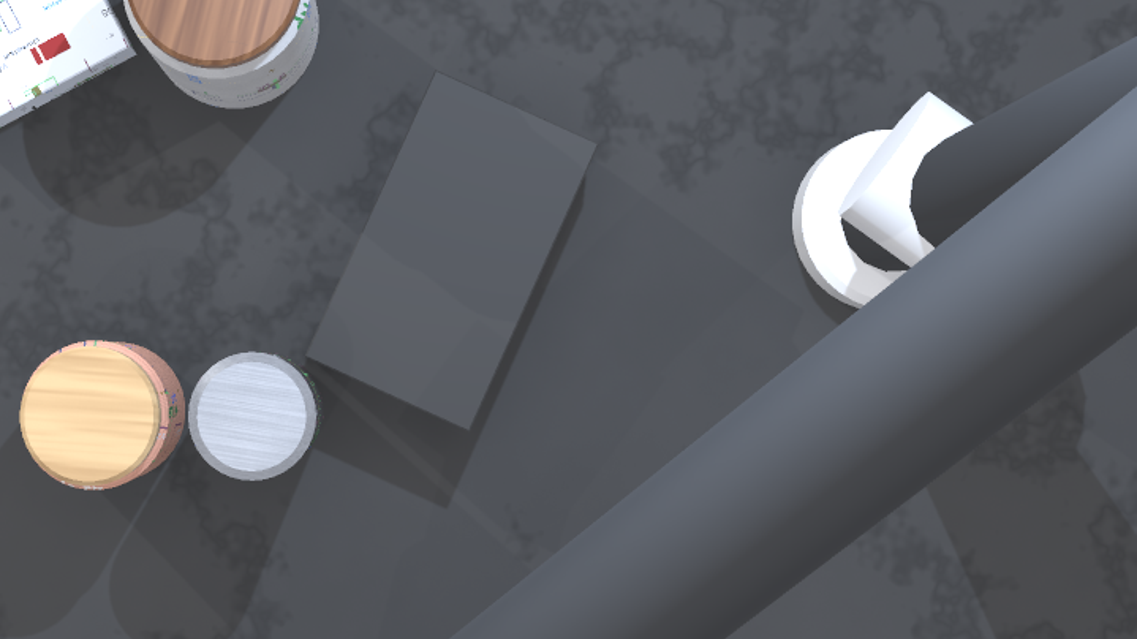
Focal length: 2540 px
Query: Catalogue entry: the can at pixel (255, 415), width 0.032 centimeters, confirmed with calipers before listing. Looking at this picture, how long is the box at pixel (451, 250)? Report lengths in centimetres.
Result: Approximately 13.9 centimeters
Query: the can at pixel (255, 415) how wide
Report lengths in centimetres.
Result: 0.032 centimeters can't be right. It looks like about 5.5 centimeters.
